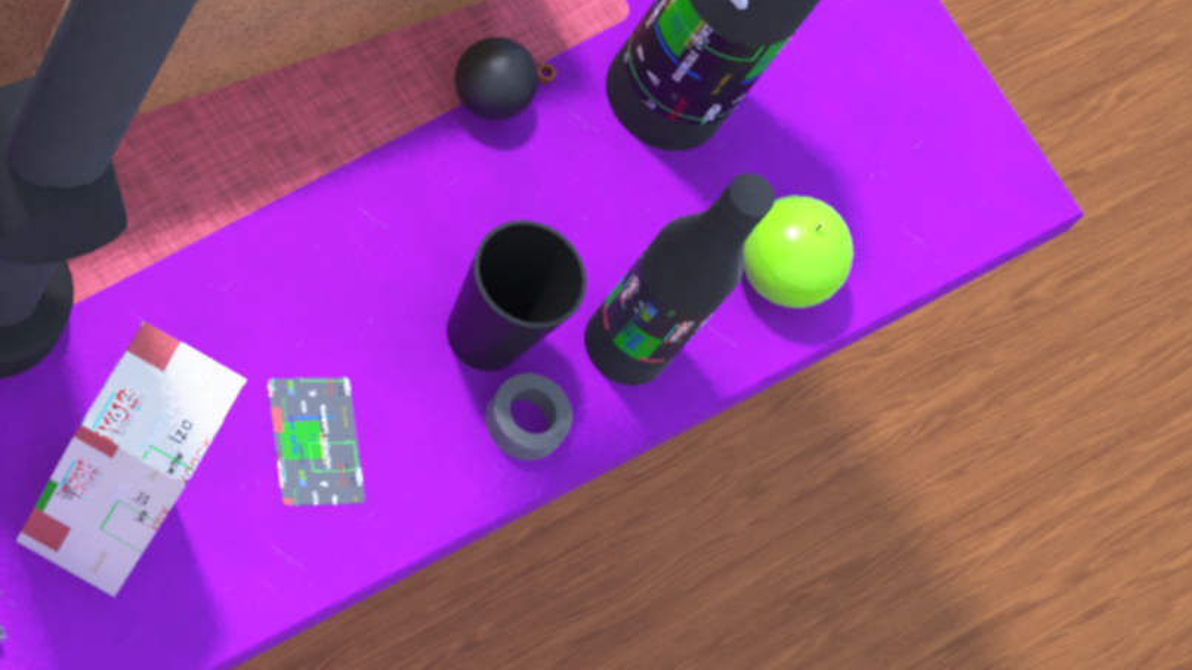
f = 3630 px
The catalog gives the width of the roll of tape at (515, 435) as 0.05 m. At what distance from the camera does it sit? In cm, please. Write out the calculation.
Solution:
Actual span = 5.0 cm (given)
Edges: (497, 391), (559, 441)
Span in pixels = √((559 - 497)² + (441 - 391)²) = 80 px
Depth = focal length · actual span / span in pixels = 3630 · 5.0 / 80 = 226.9 cm
